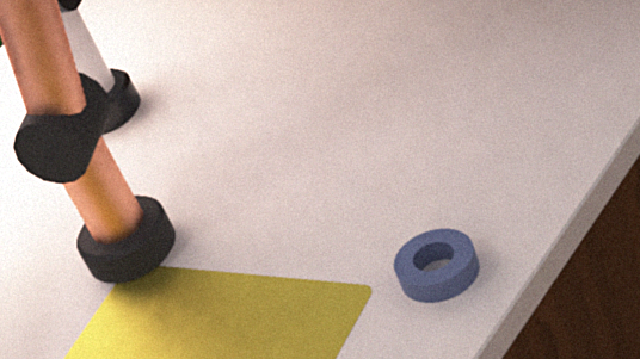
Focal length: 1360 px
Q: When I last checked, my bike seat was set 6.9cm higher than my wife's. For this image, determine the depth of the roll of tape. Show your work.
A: Physical size ~ 6.0 cm
Endpoints: (398, 278), (475, 252)
Size in the image = sqrt((475 - 398)**2 + (278 - 252)**2) = 81 px
Depth = focal length * physical size / size in the image = 1360 * 6.0 / 81 = 100.7 cm
